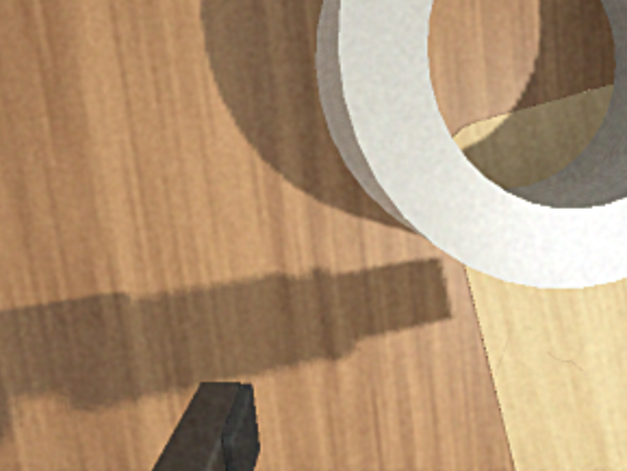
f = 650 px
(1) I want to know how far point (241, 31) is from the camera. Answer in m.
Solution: 0.183m.
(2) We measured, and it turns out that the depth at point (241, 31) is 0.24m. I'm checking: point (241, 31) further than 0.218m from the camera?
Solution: Yes.
